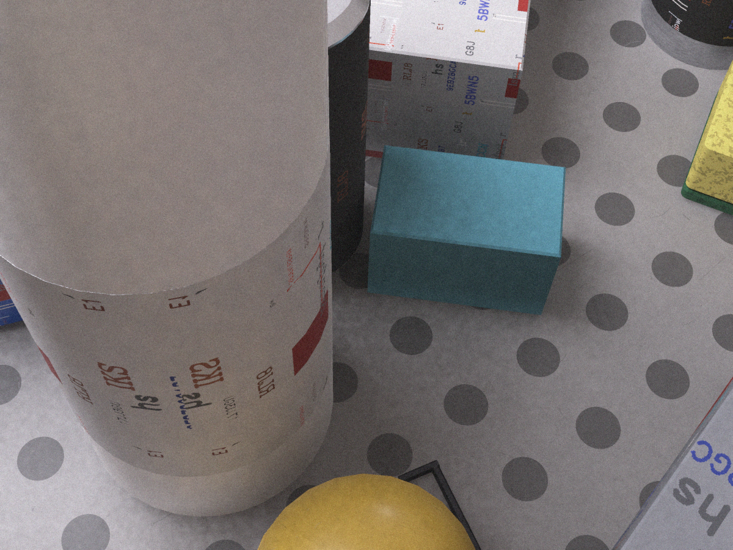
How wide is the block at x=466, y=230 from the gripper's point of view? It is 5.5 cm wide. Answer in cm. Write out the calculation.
Actual size ~ 5.5 cm (given)
Answer: 5.5 cm
